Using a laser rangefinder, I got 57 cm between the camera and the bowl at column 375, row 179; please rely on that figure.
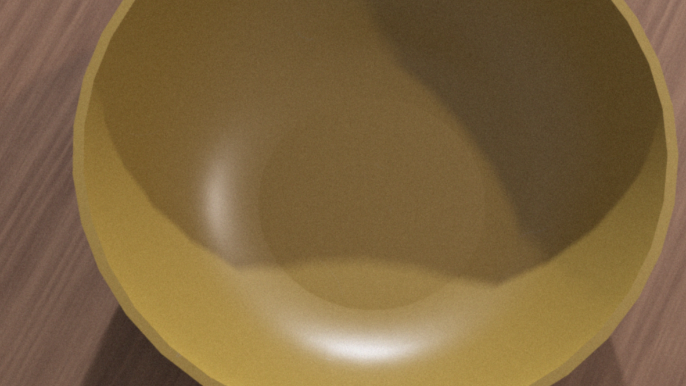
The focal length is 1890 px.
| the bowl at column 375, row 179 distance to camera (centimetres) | 57 |
